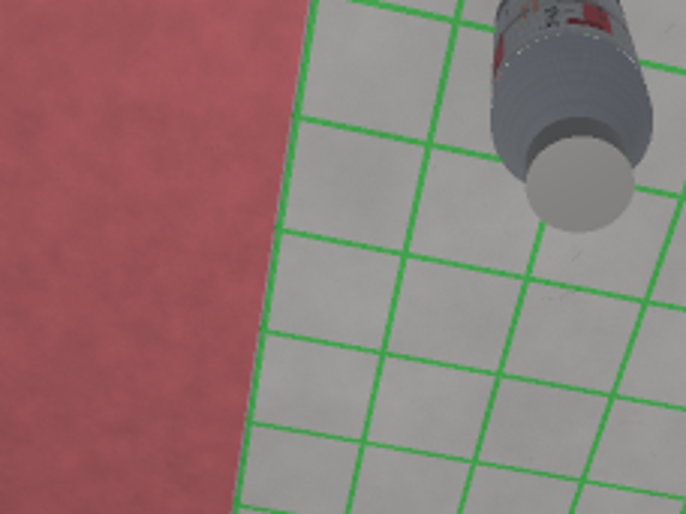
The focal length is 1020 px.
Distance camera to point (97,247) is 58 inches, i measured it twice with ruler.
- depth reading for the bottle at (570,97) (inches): 11
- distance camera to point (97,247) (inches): 58
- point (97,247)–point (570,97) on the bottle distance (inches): 50
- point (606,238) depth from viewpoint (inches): 16
